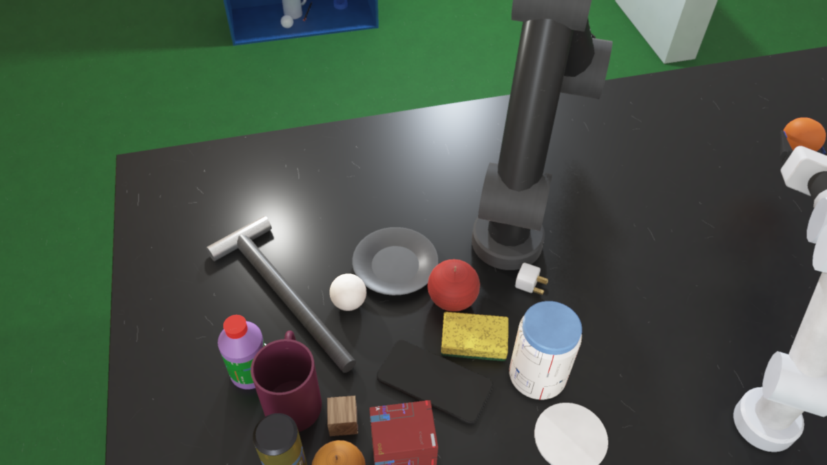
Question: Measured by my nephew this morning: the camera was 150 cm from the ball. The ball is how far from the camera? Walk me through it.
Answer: Depth = 150.0 cm (from the question)
So the depth is 150.0 cm.
